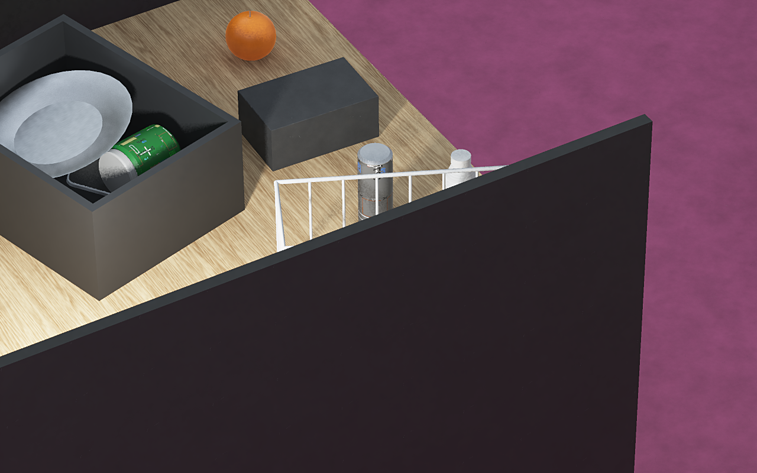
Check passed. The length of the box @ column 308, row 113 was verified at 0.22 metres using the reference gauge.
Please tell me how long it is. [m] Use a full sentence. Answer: The overall length of the box @ column 308, row 113 works out to 0.22 metres.
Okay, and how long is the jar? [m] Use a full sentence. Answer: The span of the jar along its longest direction is 0.13 metres.
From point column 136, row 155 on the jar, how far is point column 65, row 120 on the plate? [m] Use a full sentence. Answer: A straight line from point column 136, row 155 on the jar to point column 65, row 120 on the plate would be 0.17 metres long.
